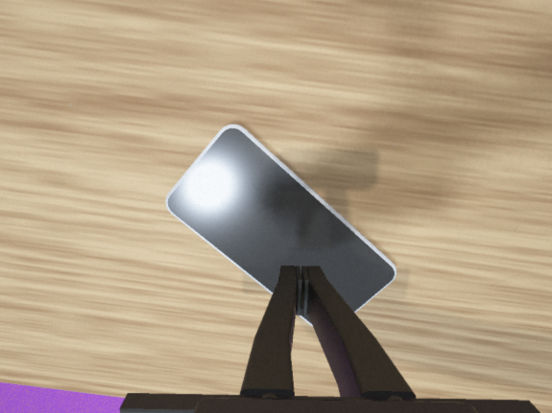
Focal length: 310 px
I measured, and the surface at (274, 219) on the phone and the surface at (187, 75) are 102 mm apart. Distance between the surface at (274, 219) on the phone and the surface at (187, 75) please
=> Straight line: 102 mm.
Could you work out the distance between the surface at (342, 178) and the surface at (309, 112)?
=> I get 46 mm.
